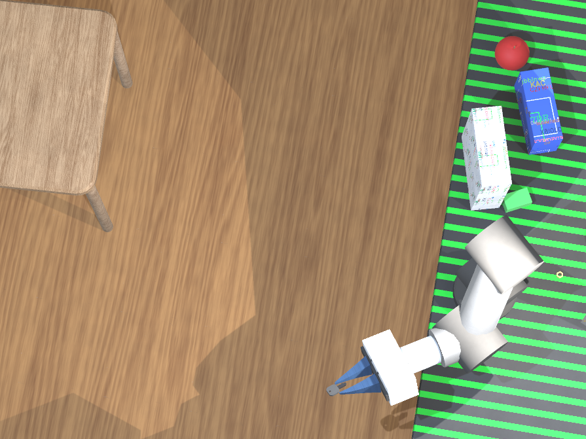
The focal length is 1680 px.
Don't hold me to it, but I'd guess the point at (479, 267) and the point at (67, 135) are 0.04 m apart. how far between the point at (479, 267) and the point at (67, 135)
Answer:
1.12 m.
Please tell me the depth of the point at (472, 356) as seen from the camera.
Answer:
3.2 m.
